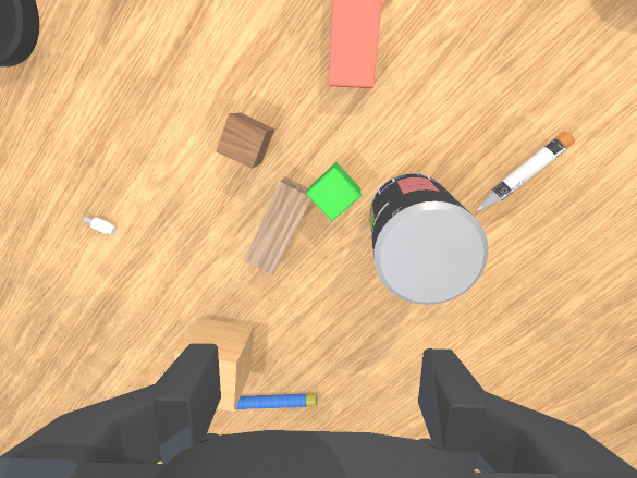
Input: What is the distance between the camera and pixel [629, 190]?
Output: Looks like 31.5 cm.
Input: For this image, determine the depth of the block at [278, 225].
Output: Estimated at 33.3 cm.
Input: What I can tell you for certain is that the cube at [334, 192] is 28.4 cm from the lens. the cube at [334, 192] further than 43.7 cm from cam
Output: No
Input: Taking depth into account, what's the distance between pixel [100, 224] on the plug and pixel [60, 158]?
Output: It comes to 6.8 cm.
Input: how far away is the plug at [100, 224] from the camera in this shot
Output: The camera is 33.8 cm from the plug at [100, 224].
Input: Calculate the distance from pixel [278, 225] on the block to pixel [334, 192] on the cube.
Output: Straight line: 5.8 cm.
